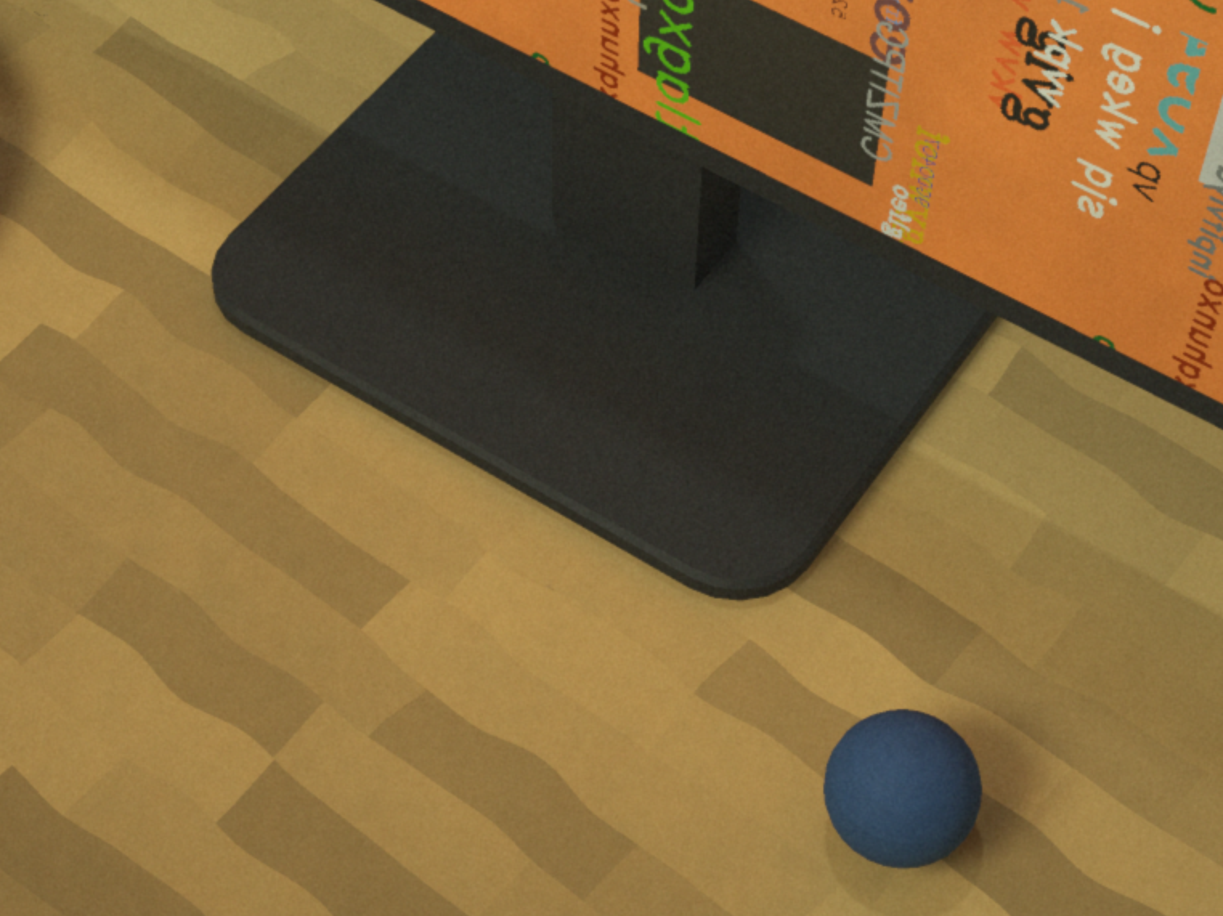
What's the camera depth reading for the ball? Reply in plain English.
Estimated at 686 mm.
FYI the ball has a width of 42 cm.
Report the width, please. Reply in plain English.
It looks closer to 42 mm, so I'd double-check that 42 cm.
